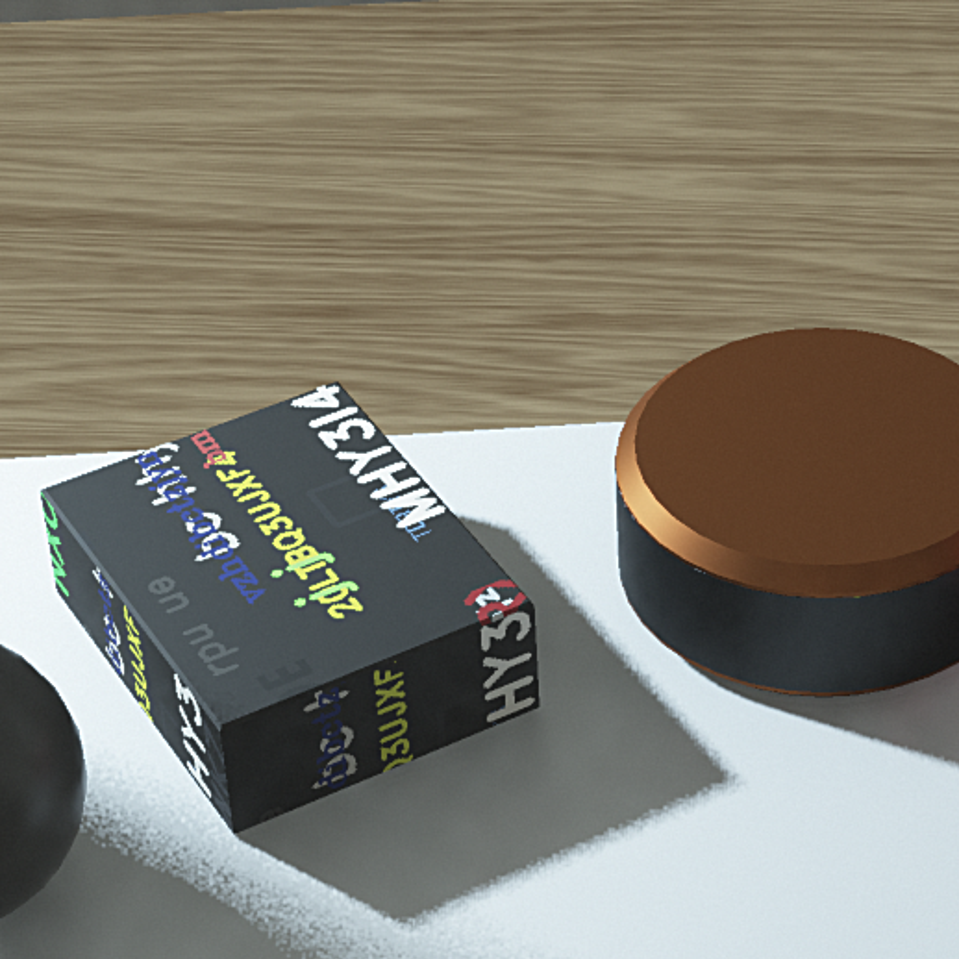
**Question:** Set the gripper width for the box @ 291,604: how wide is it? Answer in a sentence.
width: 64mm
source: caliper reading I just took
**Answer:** No need to estimate: it's 64mm.

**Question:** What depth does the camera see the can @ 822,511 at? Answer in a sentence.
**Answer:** It's 600mm away.

